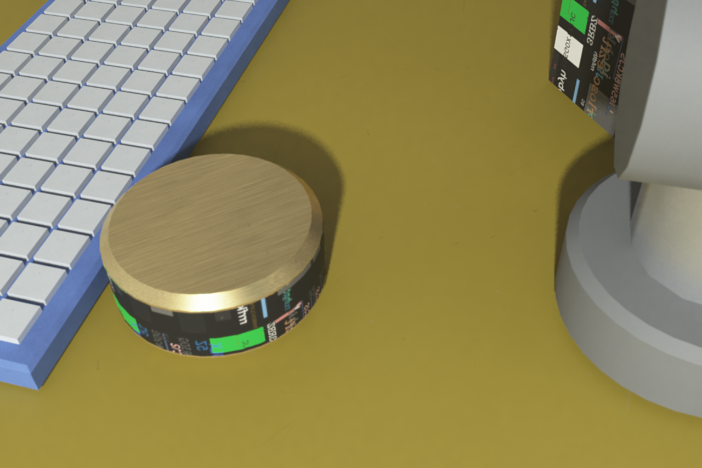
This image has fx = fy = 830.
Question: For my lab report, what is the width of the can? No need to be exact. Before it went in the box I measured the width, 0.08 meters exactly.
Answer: 0.08 meters

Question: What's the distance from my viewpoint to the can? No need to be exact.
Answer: around 0.3 meters

